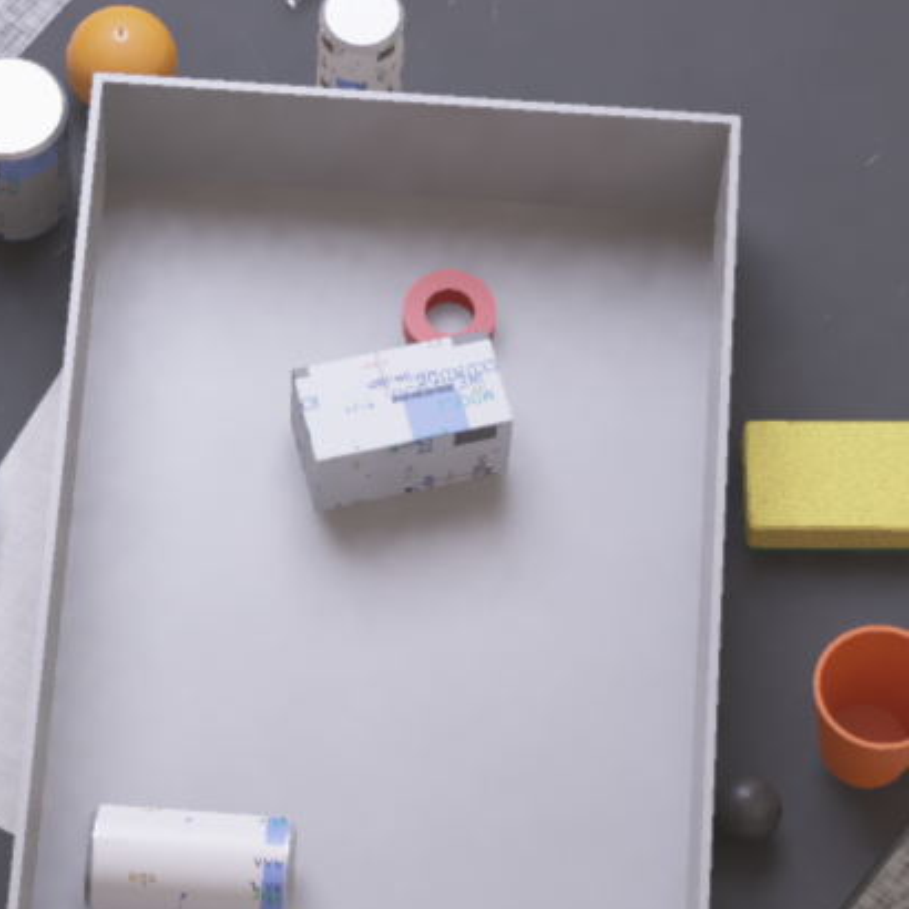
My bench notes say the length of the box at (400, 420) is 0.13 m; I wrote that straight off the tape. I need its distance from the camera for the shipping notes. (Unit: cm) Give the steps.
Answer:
Actual span = 13.0 cm (as stated)
Edges: (295, 442), (505, 398)
Apparent span = sqrt((505 - 295)**2 + (442 - 398)**2) = 215 px
Focal length ~ 5170 px
Depth = focal length * actual span / apparent span = 5170 * 13.0 / 215 = 312.6 cm
